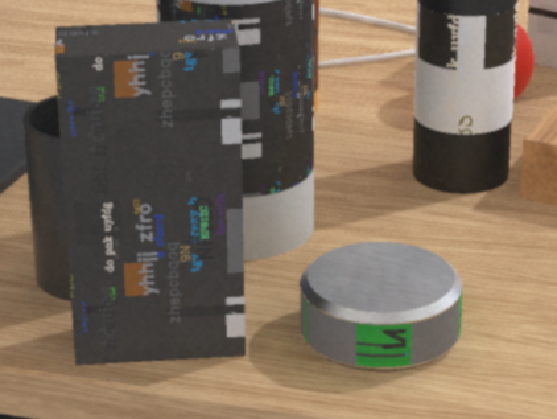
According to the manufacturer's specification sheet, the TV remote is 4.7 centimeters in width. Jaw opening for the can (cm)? 8.3
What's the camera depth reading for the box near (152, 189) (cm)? 93.3
